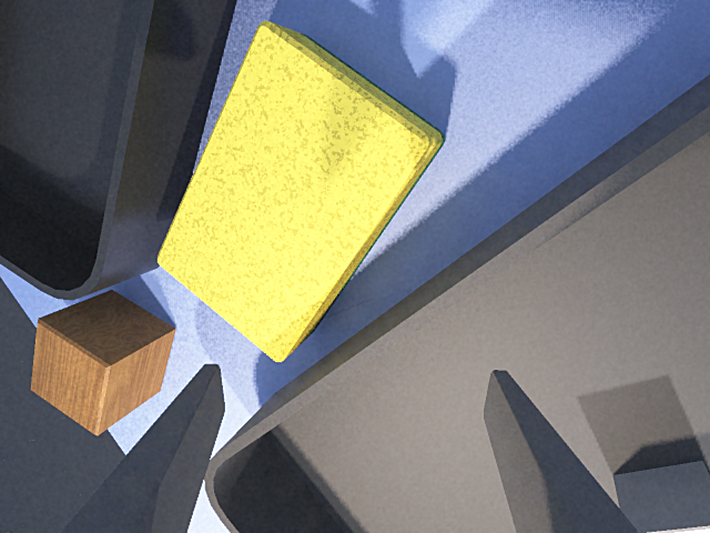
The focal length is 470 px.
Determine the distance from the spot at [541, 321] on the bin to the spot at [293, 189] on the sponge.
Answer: 11 cm
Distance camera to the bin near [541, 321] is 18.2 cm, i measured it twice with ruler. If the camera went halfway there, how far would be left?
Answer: 9.1 cm
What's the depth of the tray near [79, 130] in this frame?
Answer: 23.8 cm
